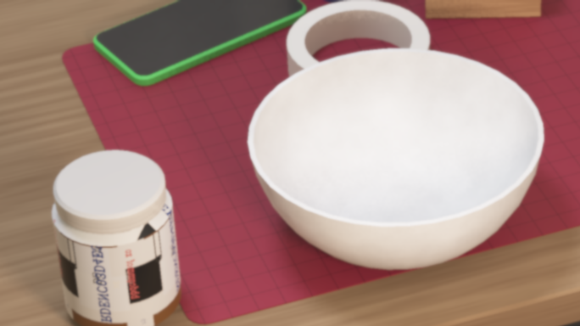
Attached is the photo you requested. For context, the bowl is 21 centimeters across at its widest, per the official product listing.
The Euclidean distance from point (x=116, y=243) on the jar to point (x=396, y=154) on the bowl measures 28 centimeters.
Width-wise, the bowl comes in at 21 centimeters.
